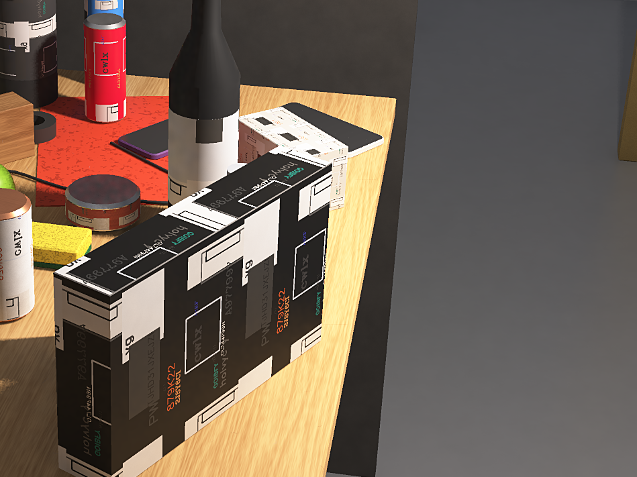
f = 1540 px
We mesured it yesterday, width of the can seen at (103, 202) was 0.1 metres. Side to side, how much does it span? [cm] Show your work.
True span ≈ 10.0 cm, as given
Answer: 10.0 cm
